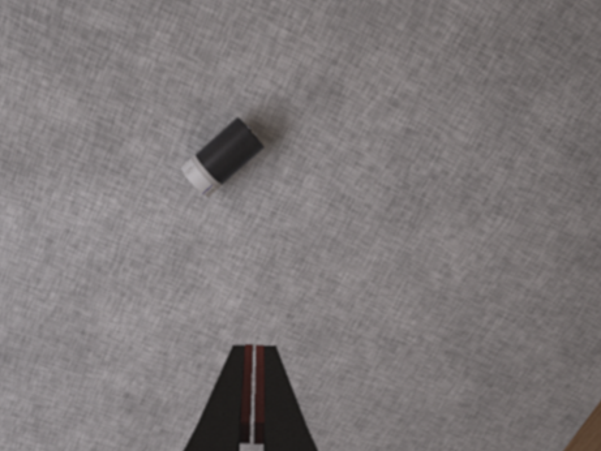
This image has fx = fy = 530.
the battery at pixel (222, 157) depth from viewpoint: 40.2cm
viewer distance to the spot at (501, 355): 54.7cm
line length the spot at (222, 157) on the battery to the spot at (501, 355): 34.9cm
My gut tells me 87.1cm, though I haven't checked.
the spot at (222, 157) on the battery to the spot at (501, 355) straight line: 34.9cm
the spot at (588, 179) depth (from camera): 49.9cm
